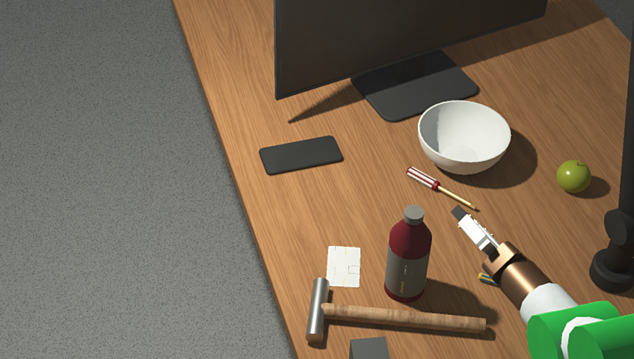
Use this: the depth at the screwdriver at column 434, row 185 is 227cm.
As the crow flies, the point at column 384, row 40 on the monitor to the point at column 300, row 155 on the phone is 37cm.
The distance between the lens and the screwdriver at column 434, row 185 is 227cm.
